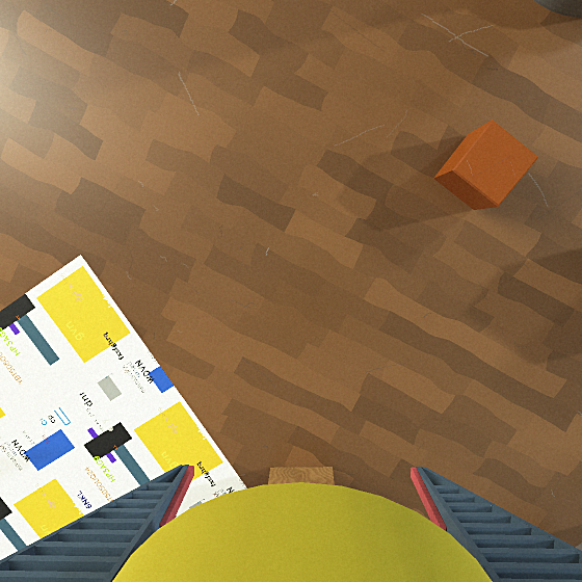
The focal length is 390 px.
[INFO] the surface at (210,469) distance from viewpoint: 0.25 meters.
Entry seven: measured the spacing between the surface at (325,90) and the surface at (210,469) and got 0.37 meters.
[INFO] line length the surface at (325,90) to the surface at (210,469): 0.37 meters.
